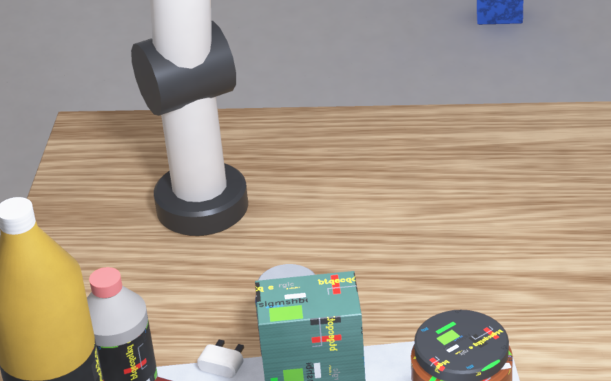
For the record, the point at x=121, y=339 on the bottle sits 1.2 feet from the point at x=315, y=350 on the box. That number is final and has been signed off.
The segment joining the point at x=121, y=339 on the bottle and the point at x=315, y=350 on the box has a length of 1.2 feet.
